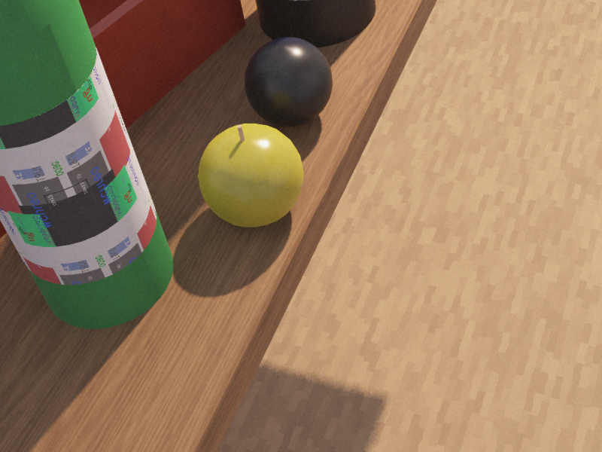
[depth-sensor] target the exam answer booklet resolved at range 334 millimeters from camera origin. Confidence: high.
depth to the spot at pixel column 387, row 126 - 1580 millimeters
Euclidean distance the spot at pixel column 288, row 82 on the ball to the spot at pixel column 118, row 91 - 120 millimeters
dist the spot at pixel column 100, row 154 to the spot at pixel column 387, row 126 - 1198 millimeters
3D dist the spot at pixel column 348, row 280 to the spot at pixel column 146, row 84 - 798 millimeters
